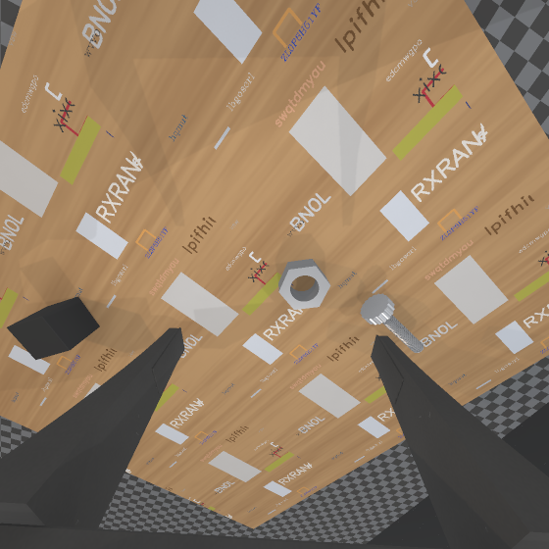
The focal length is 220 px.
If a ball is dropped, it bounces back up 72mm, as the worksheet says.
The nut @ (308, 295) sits 168mm from the camera.
